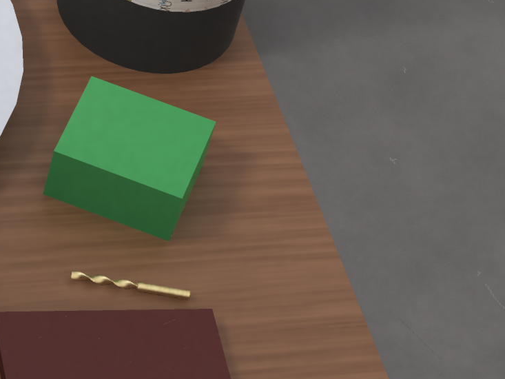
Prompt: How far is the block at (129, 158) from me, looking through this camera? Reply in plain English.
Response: Roughly 1.11 m from the viewpoint.

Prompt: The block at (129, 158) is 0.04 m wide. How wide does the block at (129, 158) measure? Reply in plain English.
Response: 0.04 m

